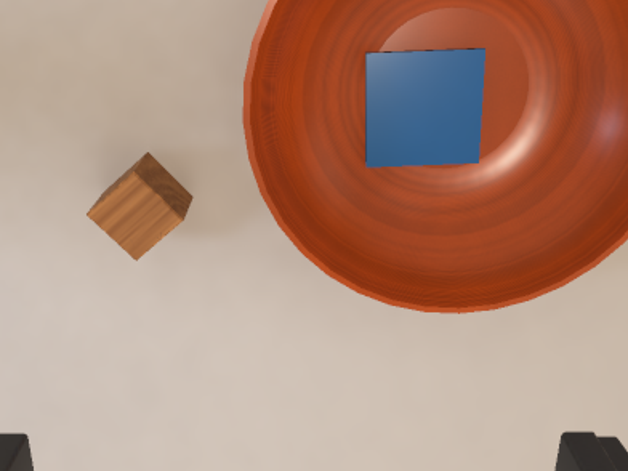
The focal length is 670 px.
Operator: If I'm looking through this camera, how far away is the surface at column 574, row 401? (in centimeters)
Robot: 41
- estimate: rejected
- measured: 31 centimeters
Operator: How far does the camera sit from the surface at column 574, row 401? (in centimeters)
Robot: 31
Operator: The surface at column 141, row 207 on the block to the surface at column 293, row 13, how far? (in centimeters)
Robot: 9
